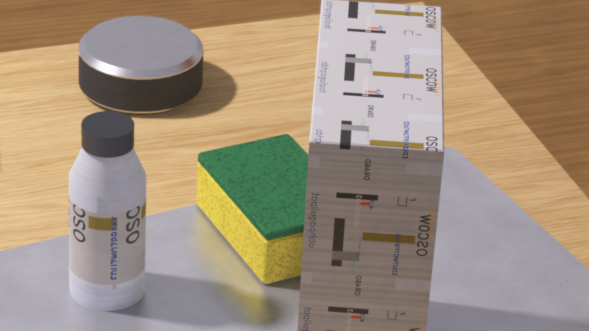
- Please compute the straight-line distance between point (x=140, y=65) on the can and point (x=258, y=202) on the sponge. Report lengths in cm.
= 18.8
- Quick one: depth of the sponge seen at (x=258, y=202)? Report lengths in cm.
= 128.6
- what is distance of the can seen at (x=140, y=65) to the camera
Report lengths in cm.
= 143
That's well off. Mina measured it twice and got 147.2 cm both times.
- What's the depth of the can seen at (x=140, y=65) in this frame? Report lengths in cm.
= 147.2
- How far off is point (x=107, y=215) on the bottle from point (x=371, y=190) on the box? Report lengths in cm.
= 22
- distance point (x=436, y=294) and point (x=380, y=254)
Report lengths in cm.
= 21.6
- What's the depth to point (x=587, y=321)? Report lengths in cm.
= 130.2
